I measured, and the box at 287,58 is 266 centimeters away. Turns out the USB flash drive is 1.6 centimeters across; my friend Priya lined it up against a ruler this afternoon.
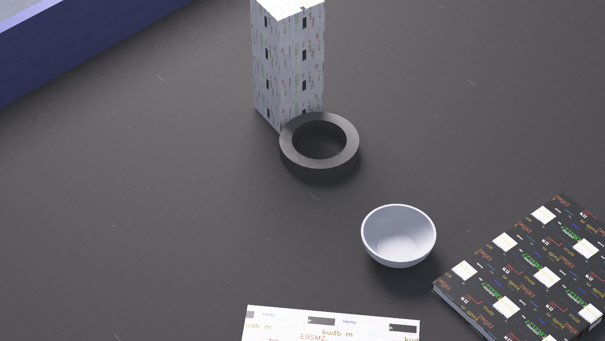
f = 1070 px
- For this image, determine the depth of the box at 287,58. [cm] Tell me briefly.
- Based on your figure, 266 centimeters.
